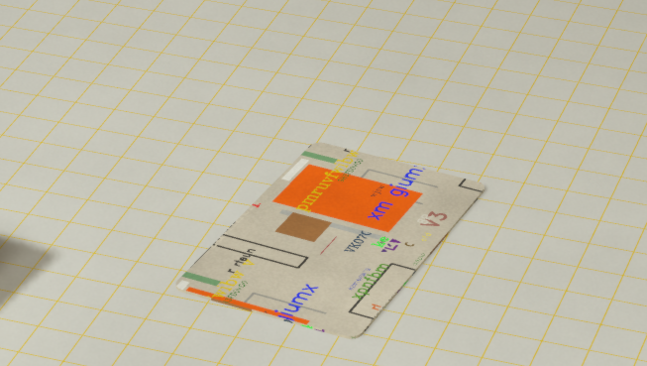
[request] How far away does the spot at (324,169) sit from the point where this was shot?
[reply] 77.7 cm
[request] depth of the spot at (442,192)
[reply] 76.6 cm
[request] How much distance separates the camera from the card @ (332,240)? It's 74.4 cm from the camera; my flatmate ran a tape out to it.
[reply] 74.4 cm
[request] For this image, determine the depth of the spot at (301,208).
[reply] 75.8 cm
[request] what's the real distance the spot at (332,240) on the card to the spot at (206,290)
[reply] 4.2 cm
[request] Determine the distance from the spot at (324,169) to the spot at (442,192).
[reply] 3.5 cm
